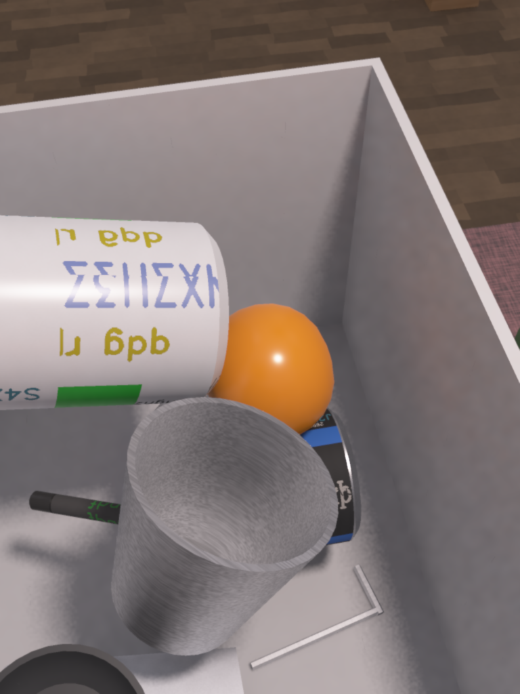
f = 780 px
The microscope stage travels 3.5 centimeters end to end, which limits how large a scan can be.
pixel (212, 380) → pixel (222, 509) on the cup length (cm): 6
